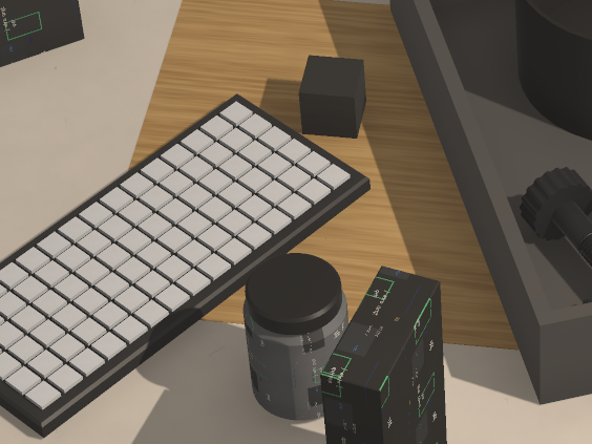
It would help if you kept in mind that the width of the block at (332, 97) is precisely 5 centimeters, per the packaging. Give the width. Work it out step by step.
Real span ≈ 5.0 cm (as stated)
No estimate is needed, so the answer is 5.0 cm.
